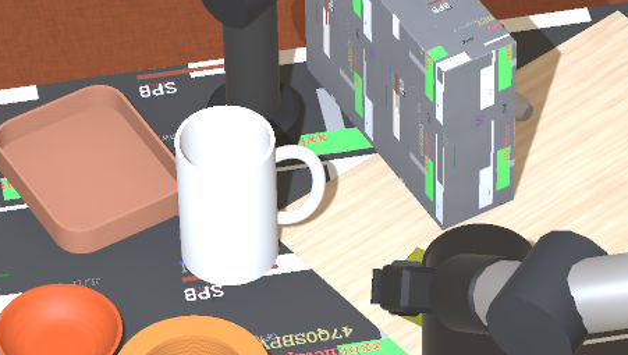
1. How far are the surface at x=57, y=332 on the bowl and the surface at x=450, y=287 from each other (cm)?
Somewhere around 52 centimetres.
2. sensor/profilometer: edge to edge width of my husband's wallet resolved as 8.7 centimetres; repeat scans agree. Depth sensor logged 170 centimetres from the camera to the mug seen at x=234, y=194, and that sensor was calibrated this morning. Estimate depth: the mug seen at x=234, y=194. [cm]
Depth: 170 centimetres.
